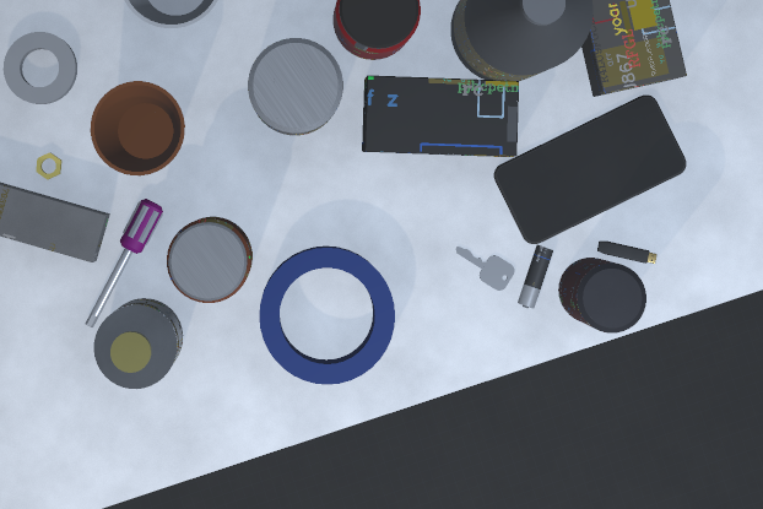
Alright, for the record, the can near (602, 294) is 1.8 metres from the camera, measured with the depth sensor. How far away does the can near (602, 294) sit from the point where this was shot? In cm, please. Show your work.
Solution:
Distance = 180.0 cm (from the question)
There's nothing to calculate: the depth is 180.0 cm.
